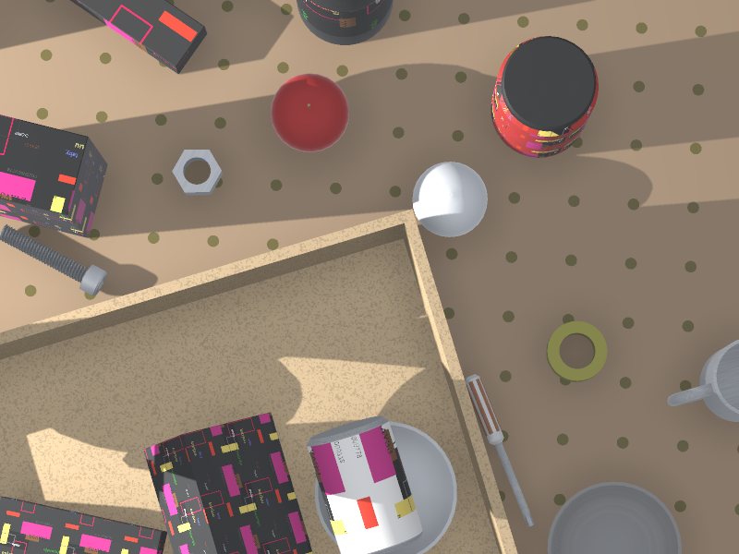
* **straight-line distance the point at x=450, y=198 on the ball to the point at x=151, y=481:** 0.37 m
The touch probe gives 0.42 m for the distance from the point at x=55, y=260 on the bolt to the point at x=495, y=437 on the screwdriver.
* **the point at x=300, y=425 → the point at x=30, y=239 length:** 0.29 m
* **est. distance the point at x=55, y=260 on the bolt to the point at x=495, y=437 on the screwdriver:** 0.42 m
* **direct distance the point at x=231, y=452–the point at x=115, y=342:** 0.17 m
